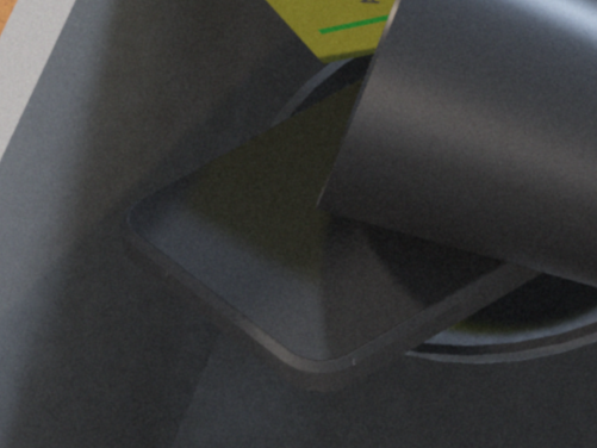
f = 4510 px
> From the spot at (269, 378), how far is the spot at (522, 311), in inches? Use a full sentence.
The spot at (269, 378) and the spot at (522, 311) are 4.7 inches apart.
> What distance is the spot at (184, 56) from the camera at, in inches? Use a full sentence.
Relative to the camera, the spot at (184, 56) sits at a depth of 40.2 inches.
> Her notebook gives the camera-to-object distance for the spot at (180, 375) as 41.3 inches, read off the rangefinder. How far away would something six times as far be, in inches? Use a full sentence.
It works out to 247.8 inches.
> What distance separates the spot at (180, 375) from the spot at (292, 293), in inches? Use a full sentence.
A string stretched from the spot at (180, 375) to the spot at (292, 293) would measure 5.6 inches.
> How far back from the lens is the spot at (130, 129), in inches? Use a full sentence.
The distance between the lens and the spot at (130, 129) is 38.4 inches.
